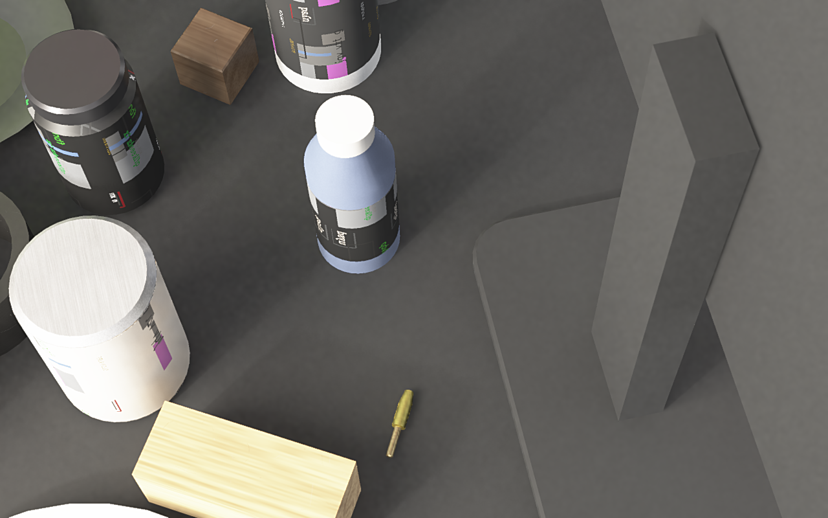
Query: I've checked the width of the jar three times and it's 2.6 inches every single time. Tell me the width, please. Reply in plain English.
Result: 2.6 inches wide.
